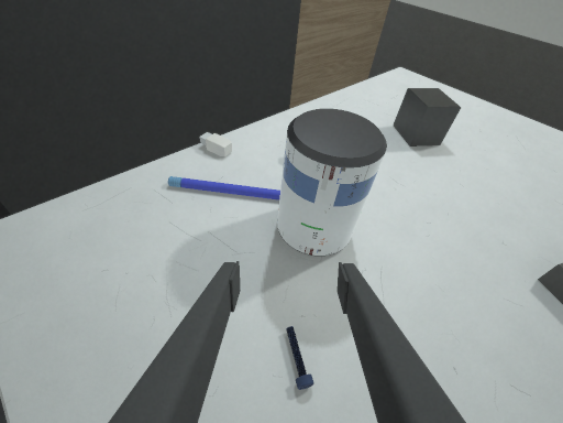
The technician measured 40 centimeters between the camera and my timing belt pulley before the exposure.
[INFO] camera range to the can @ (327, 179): 20.2 centimeters
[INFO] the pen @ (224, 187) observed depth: 31.1 centimeters
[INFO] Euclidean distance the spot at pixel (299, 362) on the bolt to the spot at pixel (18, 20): 59.3 centimeters
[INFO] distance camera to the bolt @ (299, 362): 20 centimeters
